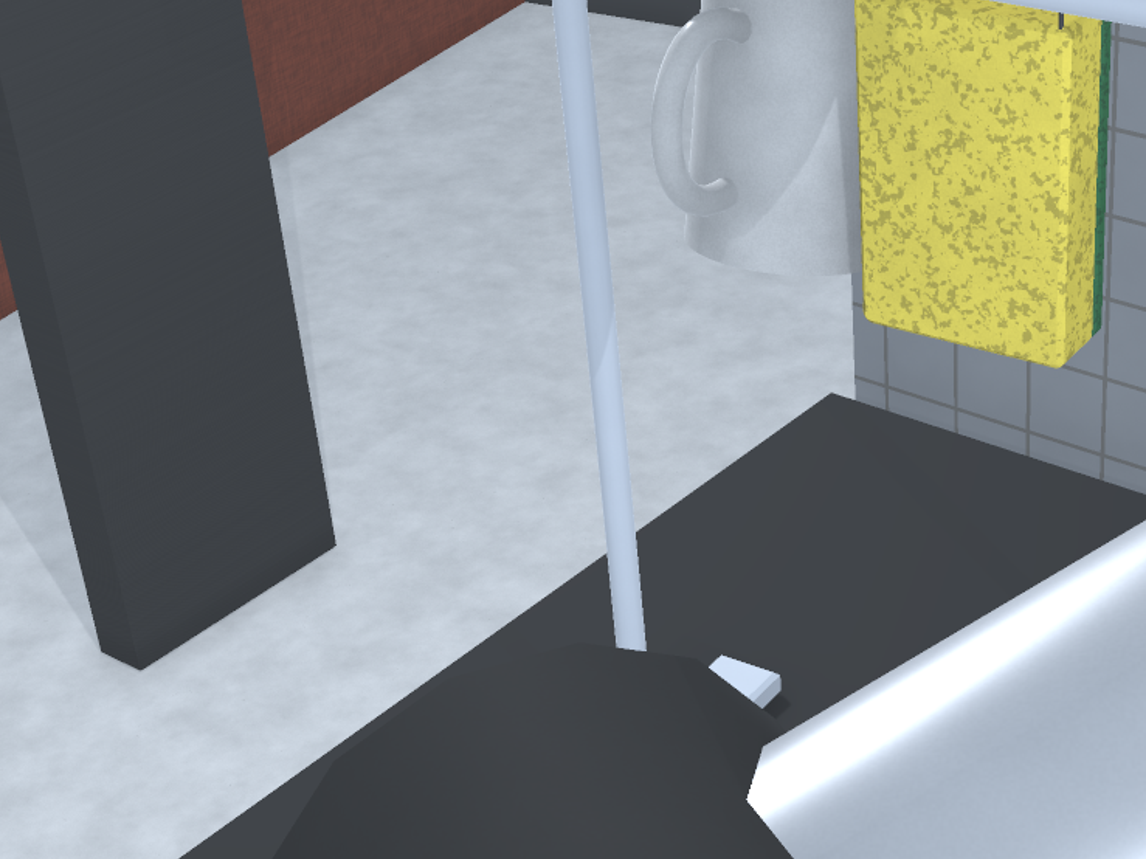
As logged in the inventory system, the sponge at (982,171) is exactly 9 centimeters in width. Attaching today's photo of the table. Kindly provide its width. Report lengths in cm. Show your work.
Actual size = 9.0 cm (given)
So the width is 9.0 cm.
